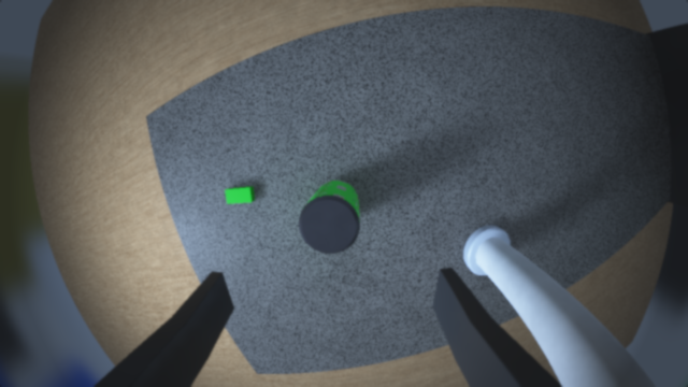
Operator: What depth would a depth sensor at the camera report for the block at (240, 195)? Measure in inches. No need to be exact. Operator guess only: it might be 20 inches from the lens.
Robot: 14
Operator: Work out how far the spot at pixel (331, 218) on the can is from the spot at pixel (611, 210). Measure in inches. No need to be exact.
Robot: 27
